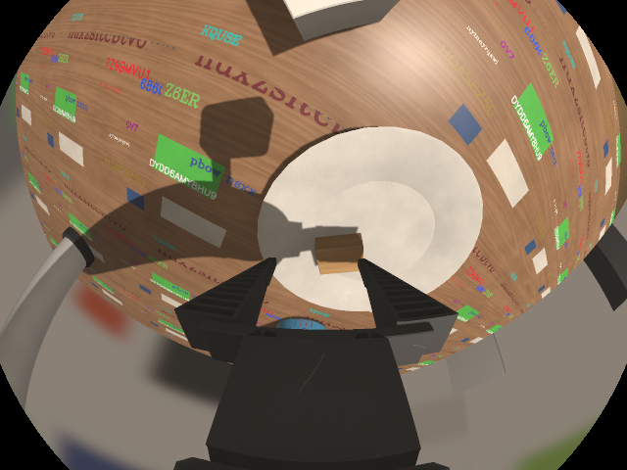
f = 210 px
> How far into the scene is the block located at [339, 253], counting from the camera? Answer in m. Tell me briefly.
That's 0.163 metres.
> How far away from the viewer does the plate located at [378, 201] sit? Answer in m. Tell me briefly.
The depth is 0.149 metres.
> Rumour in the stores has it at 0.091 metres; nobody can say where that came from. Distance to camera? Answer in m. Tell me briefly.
Close to 0.149 metres.
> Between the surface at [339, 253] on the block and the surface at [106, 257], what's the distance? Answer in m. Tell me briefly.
Roughly 0.384 metres.
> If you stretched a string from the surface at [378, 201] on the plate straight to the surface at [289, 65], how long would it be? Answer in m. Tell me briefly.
~0.111 metres
